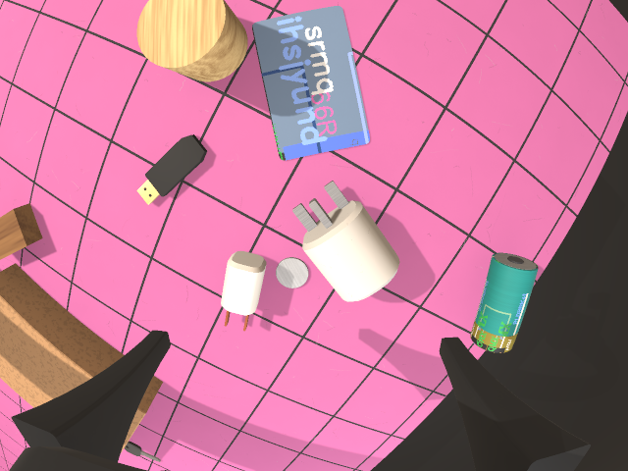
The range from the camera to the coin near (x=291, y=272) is 0.219 m.
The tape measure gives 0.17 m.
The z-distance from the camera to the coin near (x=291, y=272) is 0.17 m.
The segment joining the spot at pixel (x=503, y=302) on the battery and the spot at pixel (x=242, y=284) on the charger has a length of 0.124 m.
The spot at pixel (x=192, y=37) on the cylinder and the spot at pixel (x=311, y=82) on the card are 0.059 m apart.
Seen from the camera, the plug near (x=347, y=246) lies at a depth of 0.133 m.
